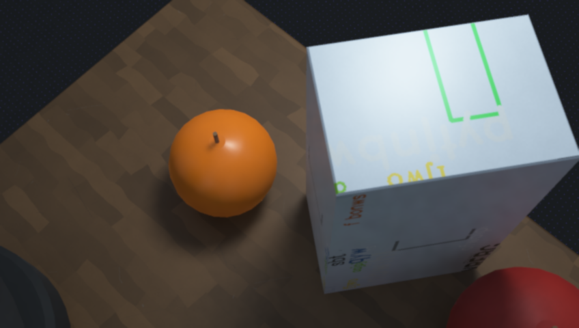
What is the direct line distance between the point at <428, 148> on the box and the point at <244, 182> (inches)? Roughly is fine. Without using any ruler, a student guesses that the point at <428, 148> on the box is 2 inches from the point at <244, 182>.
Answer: The distance is about 6 inches.
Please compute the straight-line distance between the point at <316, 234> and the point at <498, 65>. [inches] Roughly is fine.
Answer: Around 6 inches, point to point.
